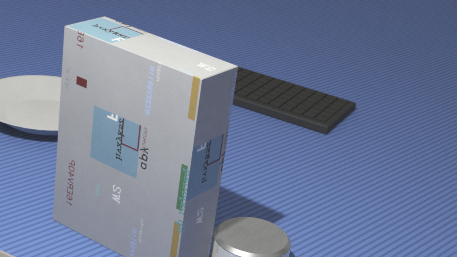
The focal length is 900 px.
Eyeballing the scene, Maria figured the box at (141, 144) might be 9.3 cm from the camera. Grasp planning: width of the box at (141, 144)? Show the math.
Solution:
Depth: about 93.9 cm
Opposite edges: (57, 137), (223, 162)
Size in the image = sqrt((223 - 57)^2 + (162 - 137)^2) = 168 px
True size = depth * size in the image / focal length = 93.9 * 168 / 900 = 17.5 cm
